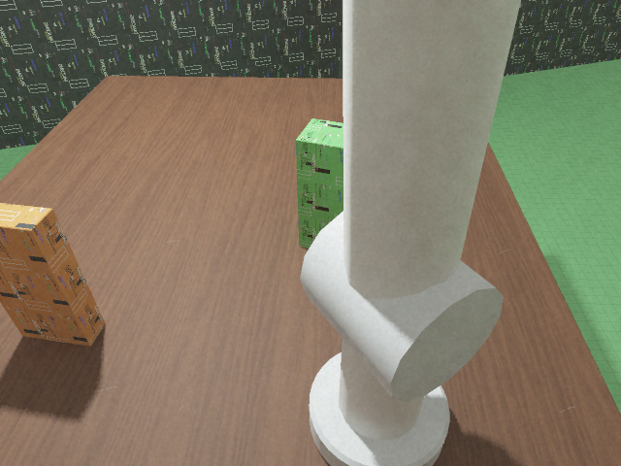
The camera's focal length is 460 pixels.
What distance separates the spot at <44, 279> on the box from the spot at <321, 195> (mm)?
Approx. 328 mm
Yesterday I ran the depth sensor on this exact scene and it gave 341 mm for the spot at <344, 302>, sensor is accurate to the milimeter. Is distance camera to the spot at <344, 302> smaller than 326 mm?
No
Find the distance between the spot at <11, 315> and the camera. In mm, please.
Approx. 560 mm
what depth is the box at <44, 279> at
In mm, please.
Approx. 501 mm
